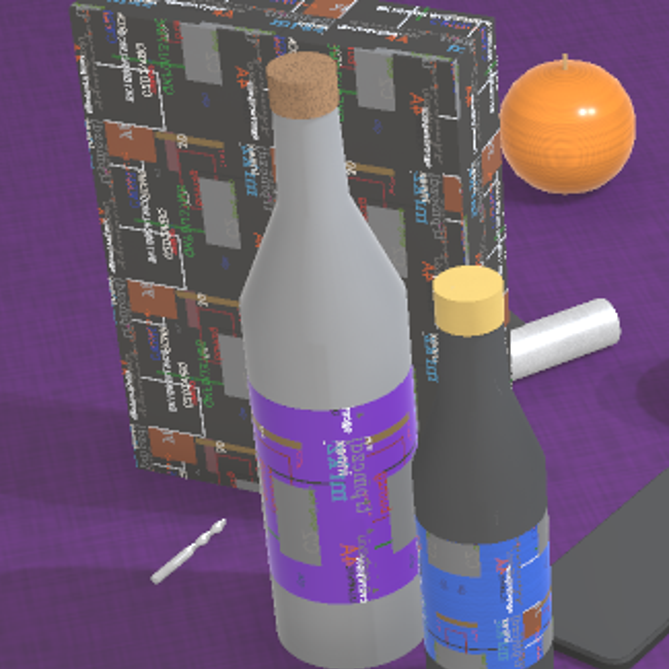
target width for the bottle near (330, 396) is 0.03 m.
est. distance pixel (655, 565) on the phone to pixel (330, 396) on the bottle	0.22 m
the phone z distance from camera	1.41 m
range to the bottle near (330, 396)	1.27 m
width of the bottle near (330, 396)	0.07 m
